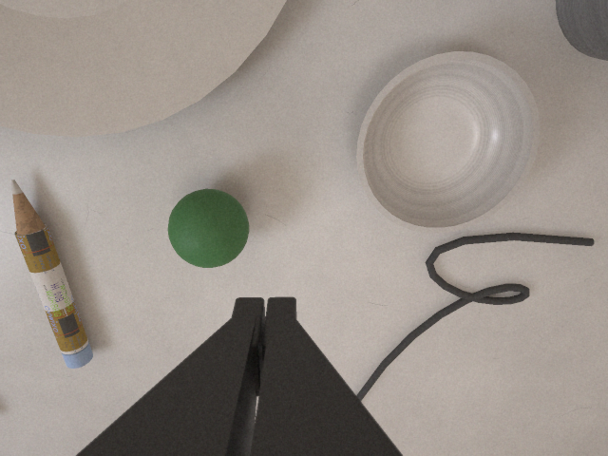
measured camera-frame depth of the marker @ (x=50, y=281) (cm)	21.9
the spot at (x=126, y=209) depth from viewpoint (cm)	21.8
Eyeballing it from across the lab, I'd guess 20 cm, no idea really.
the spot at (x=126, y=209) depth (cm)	21.8
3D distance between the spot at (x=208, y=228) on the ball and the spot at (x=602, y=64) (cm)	20.3
